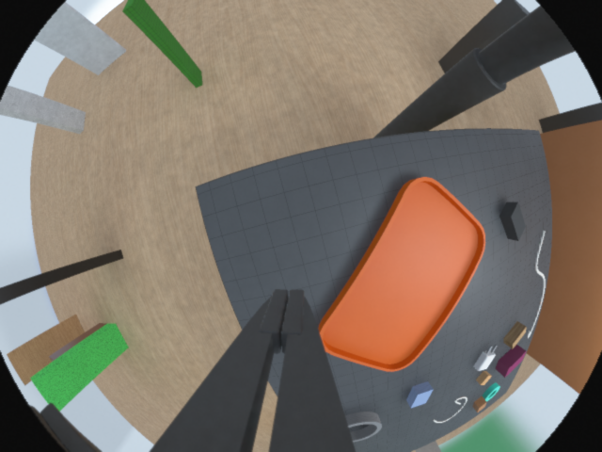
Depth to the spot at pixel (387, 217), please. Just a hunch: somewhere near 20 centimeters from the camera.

approx. 19.8 centimeters

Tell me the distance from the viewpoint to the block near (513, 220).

approx. 17.6 centimeters

